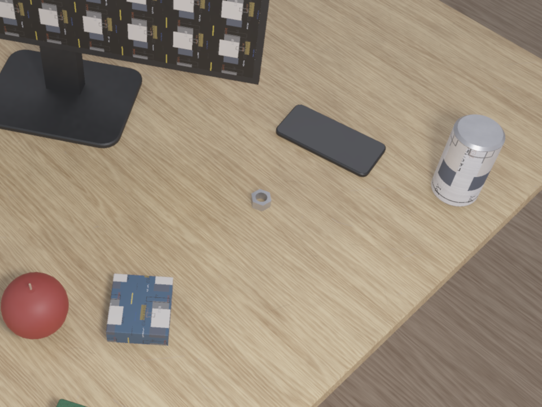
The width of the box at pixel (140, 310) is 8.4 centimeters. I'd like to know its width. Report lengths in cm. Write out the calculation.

Real size = 8.4 cm (as stated)
There's nothing to calculate: the width is 8.4 cm.
